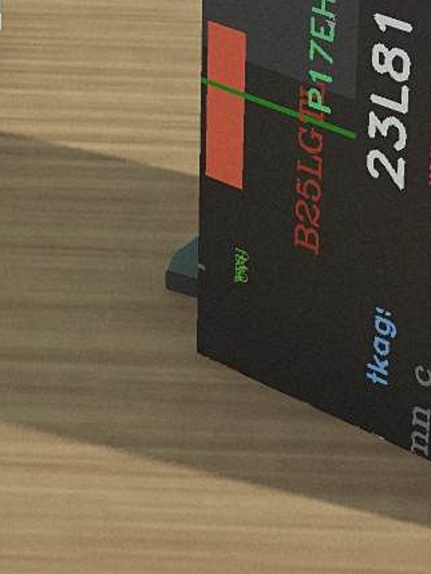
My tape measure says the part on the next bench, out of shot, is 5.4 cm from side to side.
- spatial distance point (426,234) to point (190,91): 14.7 cm.
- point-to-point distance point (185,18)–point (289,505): 19.4 cm.
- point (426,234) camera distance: 34.1 cm.
